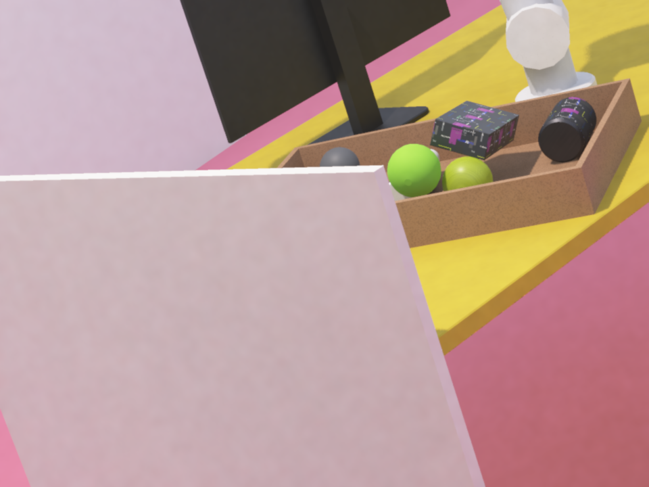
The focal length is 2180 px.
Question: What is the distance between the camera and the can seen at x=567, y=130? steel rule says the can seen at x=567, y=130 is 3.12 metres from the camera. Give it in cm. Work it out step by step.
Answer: Depth = 312.0 cm (given)
No estimate is needed, so the answer is 312.0 cm.
